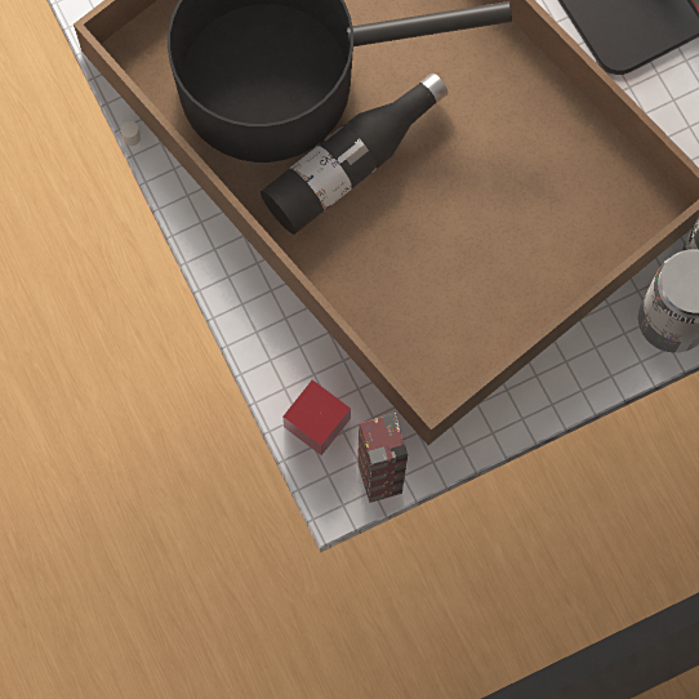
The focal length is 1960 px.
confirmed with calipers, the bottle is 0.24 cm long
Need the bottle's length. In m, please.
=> About 0.24 m, going by the photo. Is 0.24 cm a typo?
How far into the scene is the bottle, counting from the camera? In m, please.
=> 2.11 m.
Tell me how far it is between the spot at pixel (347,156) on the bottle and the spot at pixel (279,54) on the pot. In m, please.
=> 0.17 m.
